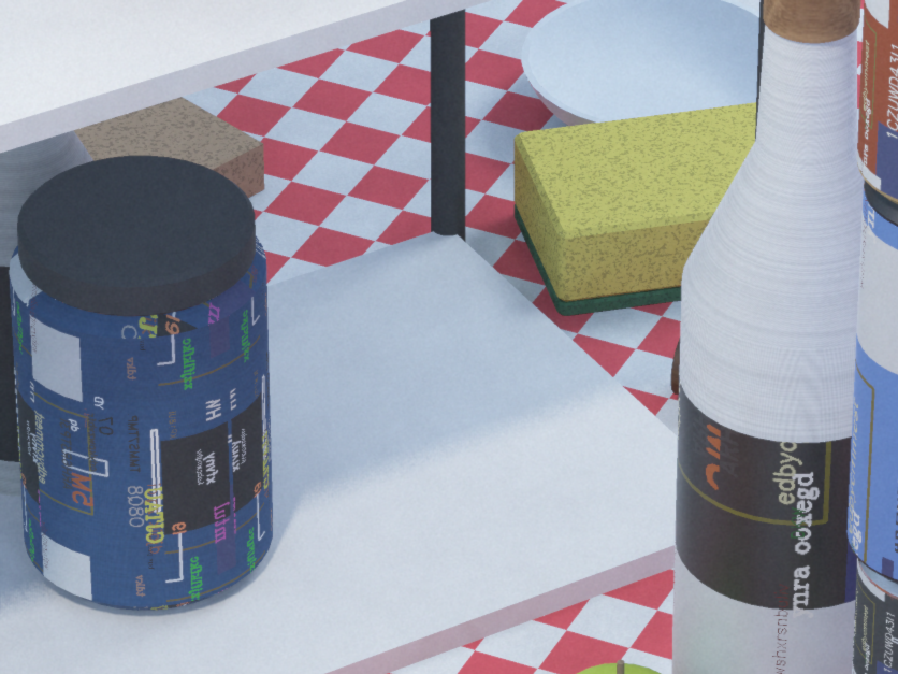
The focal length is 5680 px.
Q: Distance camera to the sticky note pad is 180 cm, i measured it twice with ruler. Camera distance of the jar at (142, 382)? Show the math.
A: True size ≈ 8.5 cm
Edges: (16, 390), (268, 375)
Size in pixels = √((268 - 16)² + (390 - 375)²) = 252 px
Depth = focal length · true size / size in pixels = 5680 · 8.5 / 252 = 191.6 cm
